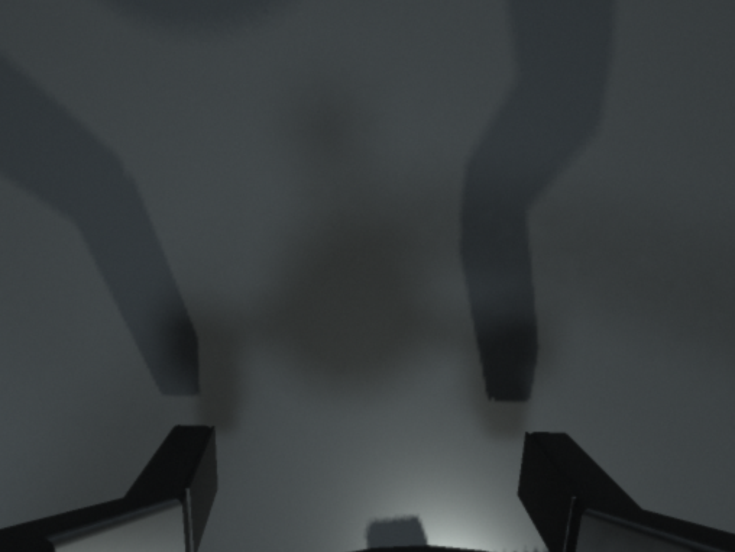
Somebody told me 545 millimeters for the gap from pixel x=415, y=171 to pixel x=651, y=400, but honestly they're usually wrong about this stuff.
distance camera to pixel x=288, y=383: 117 millimeters
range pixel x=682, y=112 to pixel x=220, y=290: 99 millimeters
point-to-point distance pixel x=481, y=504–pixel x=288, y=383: 58 millimeters
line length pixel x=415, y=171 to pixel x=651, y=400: 77 millimeters
